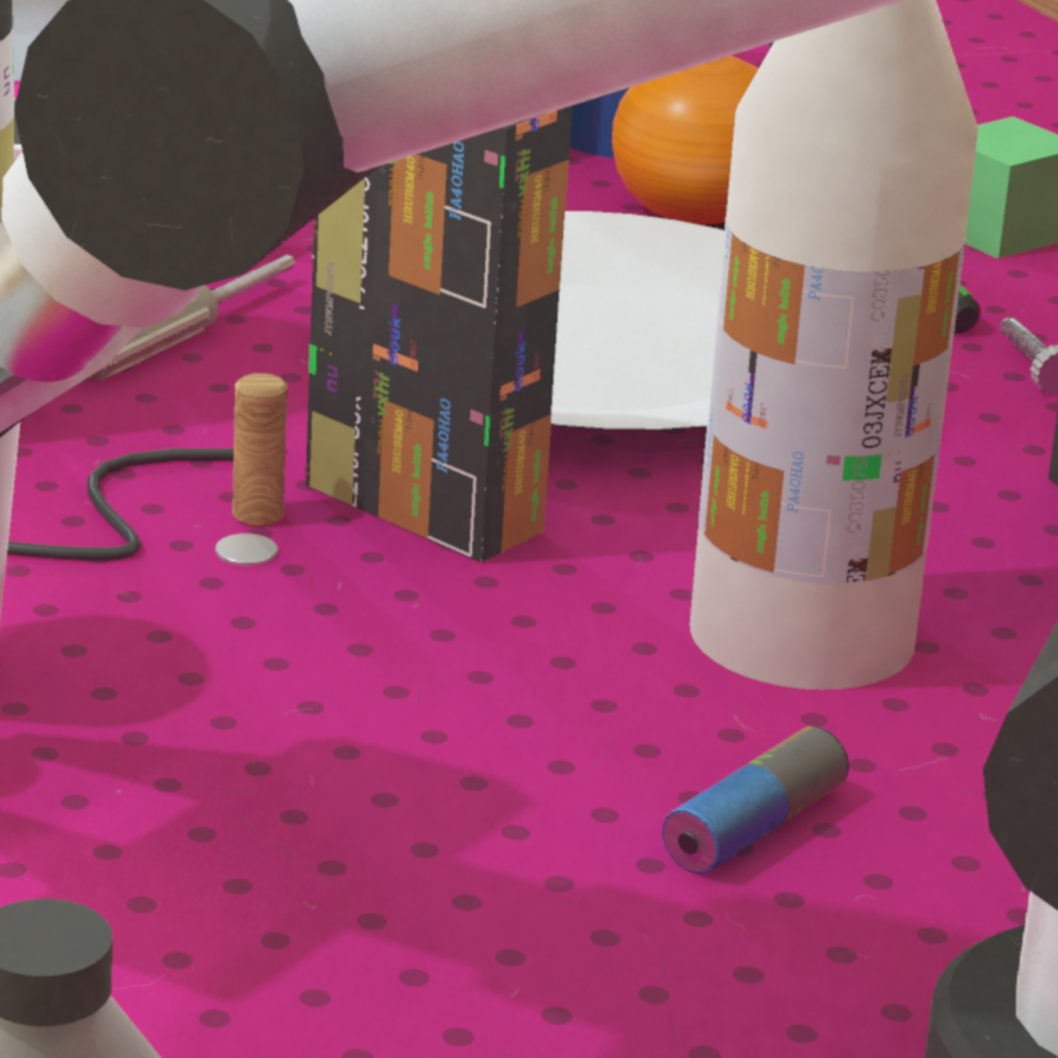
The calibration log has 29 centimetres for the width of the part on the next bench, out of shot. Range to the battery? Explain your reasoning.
Real size ≈ 2.0 cm
Opposite edges: (736, 770), (774, 827)
Size in the image = √((774 − 736)² + (827 − 770)²) = 69 px
Focal length ≈ 3390 px
Distance = focal length × real size / size in the image = 3390 × 2.0 / 69 = 98.3 cm
